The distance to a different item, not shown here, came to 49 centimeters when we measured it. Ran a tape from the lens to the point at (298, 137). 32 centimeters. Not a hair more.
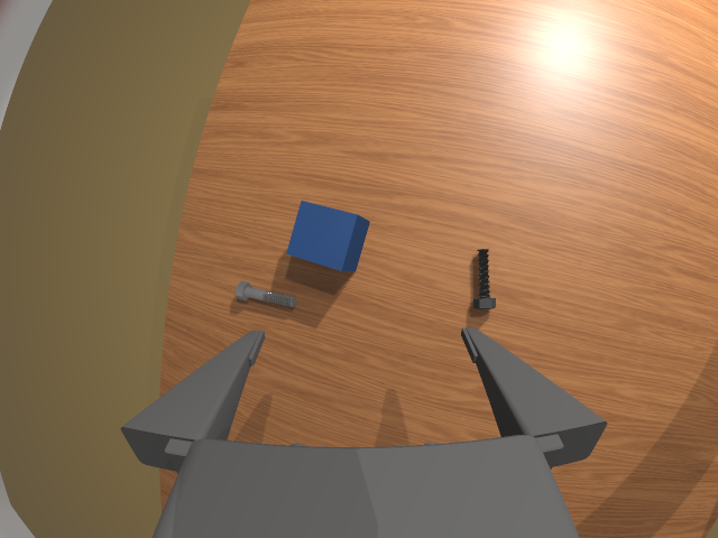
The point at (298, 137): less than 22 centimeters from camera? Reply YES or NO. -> NO
